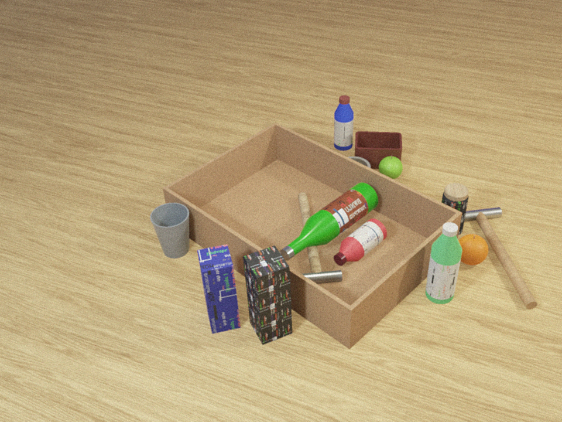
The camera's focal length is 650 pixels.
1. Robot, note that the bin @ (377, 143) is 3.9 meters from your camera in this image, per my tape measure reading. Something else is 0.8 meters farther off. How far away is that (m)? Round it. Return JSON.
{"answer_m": 4.7}
